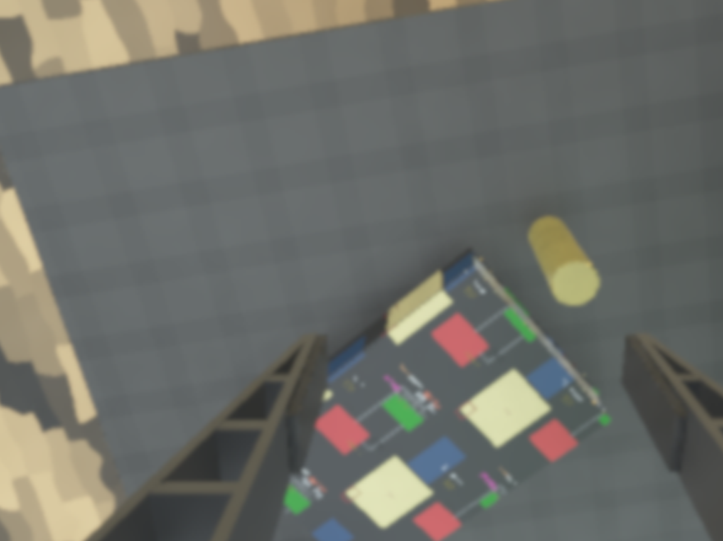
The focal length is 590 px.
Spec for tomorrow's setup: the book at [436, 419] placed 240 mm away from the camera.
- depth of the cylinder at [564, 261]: 329 mm.
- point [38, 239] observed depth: 451 mm.
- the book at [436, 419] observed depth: 437 mm.
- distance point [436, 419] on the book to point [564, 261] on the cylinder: 164 mm.
